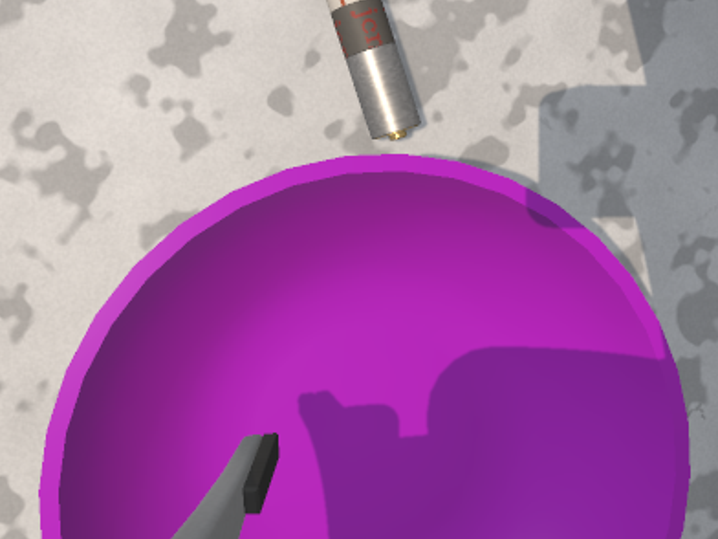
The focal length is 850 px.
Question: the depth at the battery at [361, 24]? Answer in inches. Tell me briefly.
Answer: Estimated at 6.3 inches.

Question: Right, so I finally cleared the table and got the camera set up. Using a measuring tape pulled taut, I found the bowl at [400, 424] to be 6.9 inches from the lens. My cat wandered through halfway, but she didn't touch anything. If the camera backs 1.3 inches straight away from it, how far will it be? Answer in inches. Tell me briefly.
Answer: That would be 8.2 inches.

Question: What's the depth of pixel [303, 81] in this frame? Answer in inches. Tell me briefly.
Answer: 6.7 inches from the camera.

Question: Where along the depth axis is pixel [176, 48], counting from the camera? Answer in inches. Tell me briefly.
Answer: 6.5 inches from the camera.

